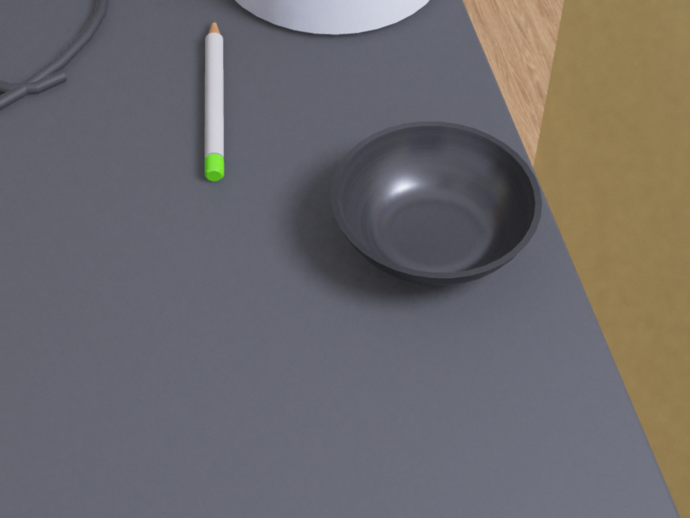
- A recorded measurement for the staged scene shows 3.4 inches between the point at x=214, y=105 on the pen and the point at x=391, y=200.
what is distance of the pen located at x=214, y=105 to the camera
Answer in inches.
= 23.1
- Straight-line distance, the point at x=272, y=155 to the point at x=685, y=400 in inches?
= 19.3
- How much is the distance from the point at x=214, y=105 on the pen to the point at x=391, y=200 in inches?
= 3.4
